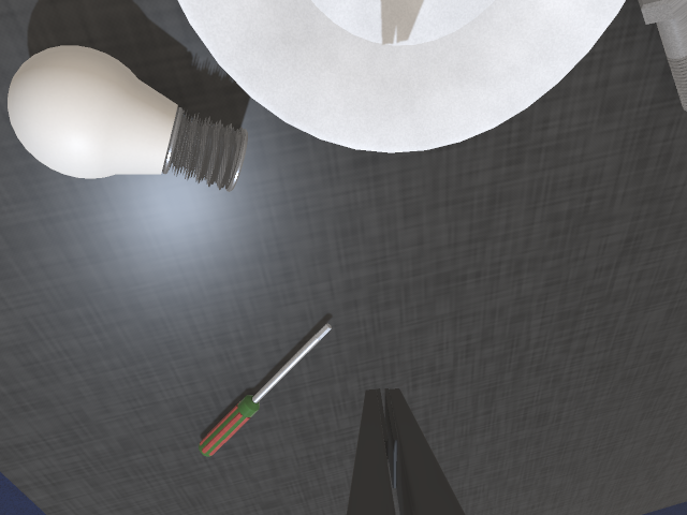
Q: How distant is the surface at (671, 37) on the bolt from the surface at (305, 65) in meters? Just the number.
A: 0.157
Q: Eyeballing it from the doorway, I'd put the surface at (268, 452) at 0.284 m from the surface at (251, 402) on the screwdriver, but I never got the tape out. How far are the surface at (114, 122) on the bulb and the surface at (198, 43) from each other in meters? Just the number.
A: 0.05
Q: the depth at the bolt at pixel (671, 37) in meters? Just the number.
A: 0.2
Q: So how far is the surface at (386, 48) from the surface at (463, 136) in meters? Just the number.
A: 0.047
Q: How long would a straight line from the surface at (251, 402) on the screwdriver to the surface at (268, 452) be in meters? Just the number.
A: 0.069
